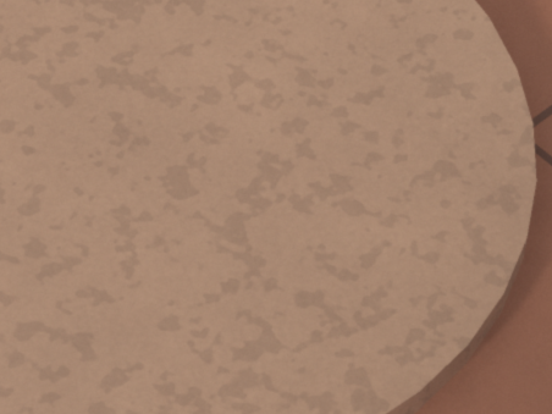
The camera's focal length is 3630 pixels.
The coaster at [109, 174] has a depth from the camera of 44.1 centimeters.
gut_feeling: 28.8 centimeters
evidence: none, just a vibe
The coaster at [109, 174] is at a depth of 44.1 centimeters.
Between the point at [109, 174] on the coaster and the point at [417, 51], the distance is 4.4 centimeters.
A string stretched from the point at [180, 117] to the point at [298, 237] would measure 2.3 centimeters.
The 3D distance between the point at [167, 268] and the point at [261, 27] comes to 4.1 centimeters.
